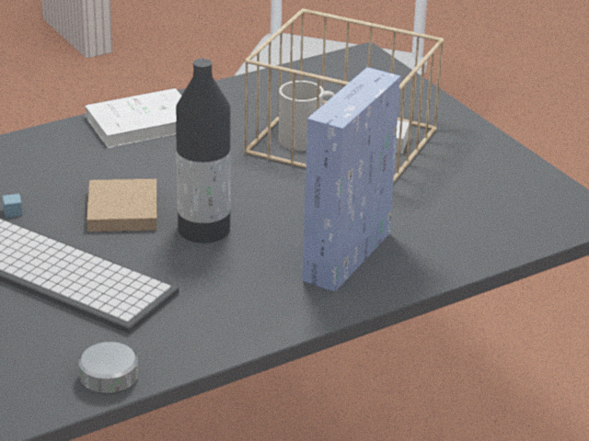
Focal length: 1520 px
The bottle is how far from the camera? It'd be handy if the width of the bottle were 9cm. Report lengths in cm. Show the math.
Real size ≈ 8.6 cm
Edge pixels: (176, 151), (229, 151)
Size in pixels = 229 - 176 = 53 px
Distance = focal length * real size / size in pixels = 1520 * 8.6 / 53 = 246.6 cm
